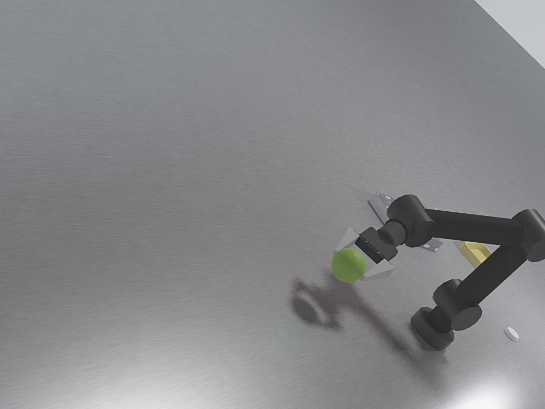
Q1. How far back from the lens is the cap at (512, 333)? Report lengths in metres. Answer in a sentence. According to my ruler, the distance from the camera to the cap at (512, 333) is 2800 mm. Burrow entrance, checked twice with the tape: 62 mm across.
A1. The distance from the camera to the cap at (512, 333) is 2.8 m.

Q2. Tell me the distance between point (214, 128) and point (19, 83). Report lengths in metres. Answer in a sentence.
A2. The Euclidean distance from point (214, 128) to point (19, 83) measures 0.59 m.

